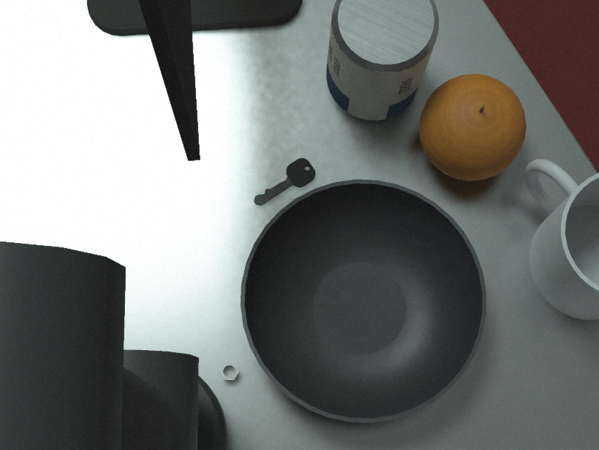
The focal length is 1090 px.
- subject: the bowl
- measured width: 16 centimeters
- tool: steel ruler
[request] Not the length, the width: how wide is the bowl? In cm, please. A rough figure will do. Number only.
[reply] 16
